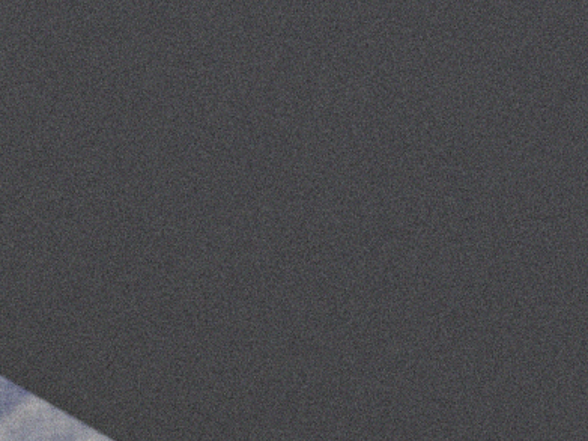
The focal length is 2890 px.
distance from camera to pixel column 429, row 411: 353mm
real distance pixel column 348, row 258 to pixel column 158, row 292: 40mm
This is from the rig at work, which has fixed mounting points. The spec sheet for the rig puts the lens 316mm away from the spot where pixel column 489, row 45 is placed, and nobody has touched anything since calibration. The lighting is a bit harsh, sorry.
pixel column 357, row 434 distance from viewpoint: 365mm
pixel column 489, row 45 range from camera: 316mm
